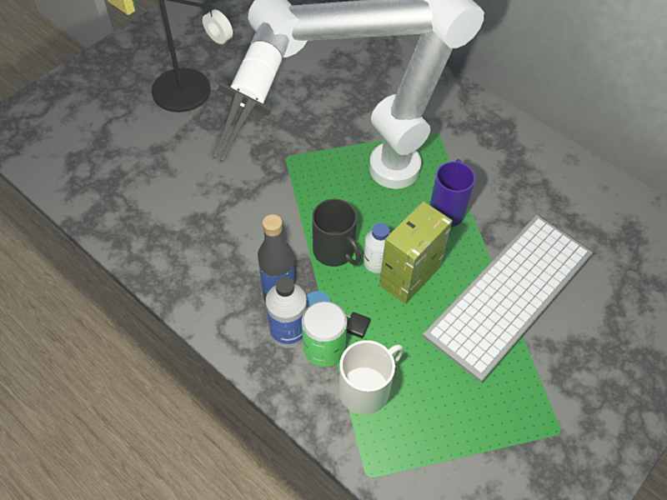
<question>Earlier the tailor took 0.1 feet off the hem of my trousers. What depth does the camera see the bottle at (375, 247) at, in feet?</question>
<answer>It's about 4.3 feet away.</answer>
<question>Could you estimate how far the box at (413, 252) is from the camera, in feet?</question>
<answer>3.9 feet.</answer>
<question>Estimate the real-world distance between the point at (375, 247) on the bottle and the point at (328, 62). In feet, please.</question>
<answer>About 1.9 feet.</answer>
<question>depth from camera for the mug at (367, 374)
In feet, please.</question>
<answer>I'd estimate 4.1 feet.</answer>
